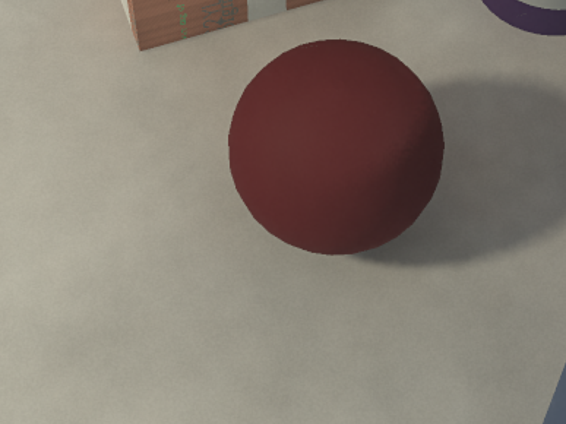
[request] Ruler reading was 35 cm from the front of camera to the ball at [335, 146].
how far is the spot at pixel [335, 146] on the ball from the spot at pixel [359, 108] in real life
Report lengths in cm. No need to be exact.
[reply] I get 1 cm.
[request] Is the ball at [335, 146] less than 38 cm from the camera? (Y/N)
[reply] Y
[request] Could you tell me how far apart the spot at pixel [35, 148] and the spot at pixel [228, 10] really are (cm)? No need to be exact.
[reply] It comes to 7 cm.
